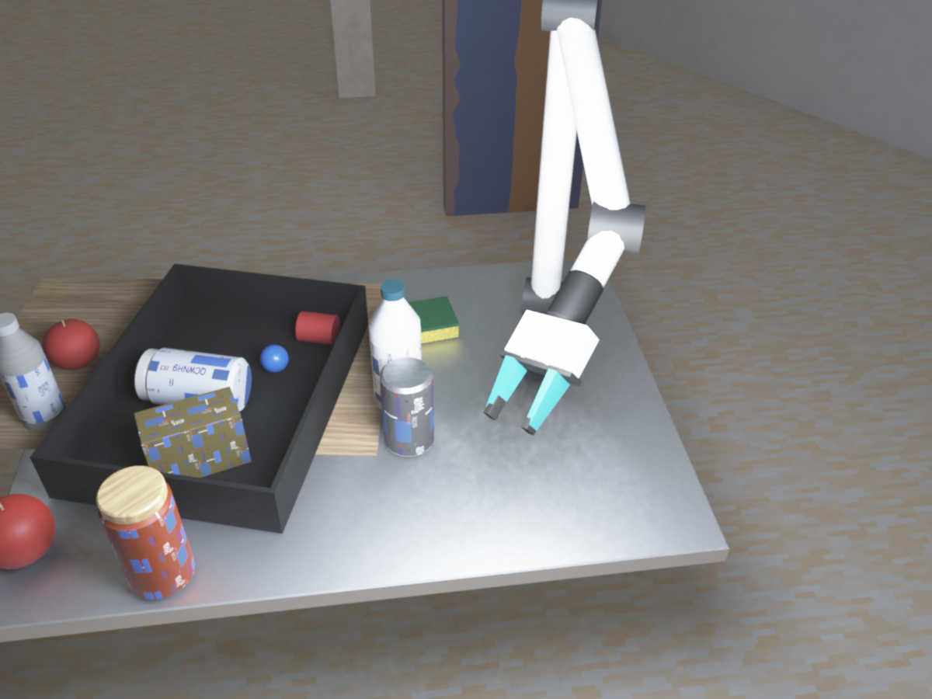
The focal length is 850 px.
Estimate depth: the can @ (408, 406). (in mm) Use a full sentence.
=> Relative to the camera, the can @ (408, 406) sits at a depth of 1045 millimetres.
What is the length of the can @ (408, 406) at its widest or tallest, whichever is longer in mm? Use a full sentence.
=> The overall length of the can @ (408, 406) works out to 131 millimetres.
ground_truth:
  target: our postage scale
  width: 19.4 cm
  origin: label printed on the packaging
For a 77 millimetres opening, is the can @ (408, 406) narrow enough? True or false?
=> true
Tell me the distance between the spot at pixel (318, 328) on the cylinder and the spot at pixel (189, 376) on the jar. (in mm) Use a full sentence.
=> A string stretched from the spot at pixel (318, 328) on the cylinder to the spot at pixel (189, 376) on the jar would measure 205 millimetres.
